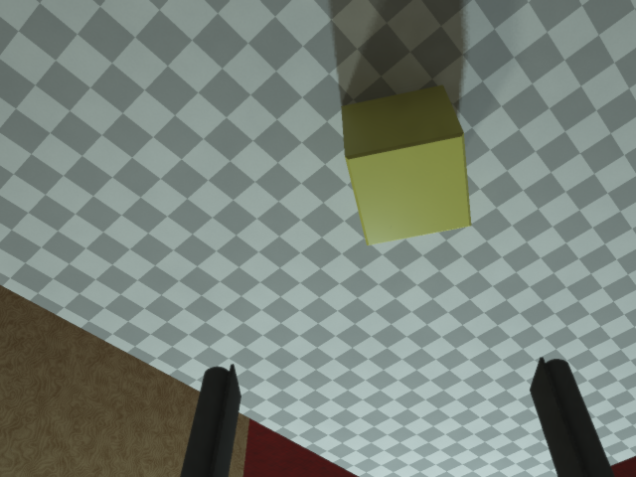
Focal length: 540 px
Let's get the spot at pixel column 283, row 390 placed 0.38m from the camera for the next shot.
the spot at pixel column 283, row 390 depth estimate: 0.34m
